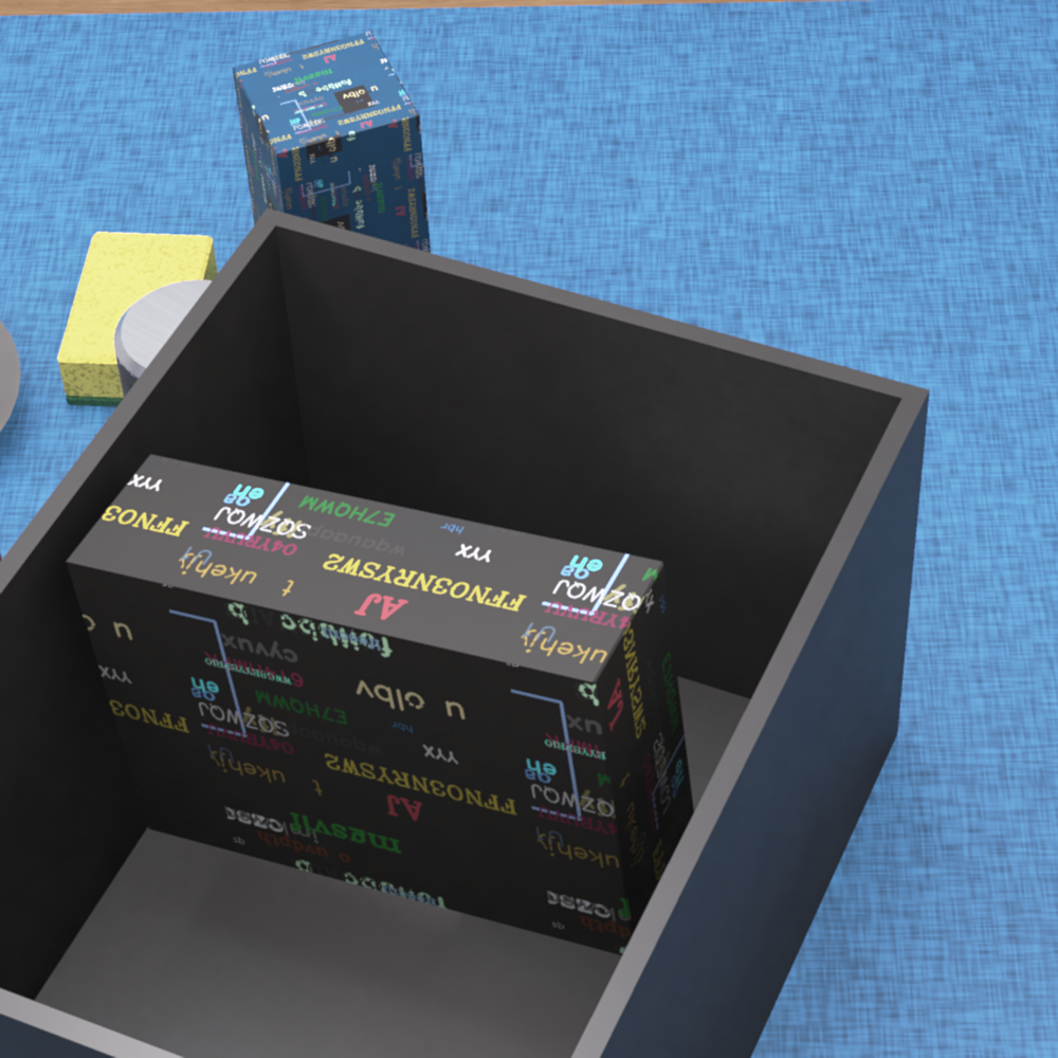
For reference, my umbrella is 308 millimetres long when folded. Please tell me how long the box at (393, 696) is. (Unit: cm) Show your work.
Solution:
Distance ~ 113.5 cm
Opposite edges: (91, 643), (688, 768)
Apparent size = sqrt((688 - 91)**2 + (768 - 643)**2) = 610 px
Focal length ~ 2880 px
Actual size = distance * apparent size / focal length = 113.5 * 610 / 2880 = 24.0 cm
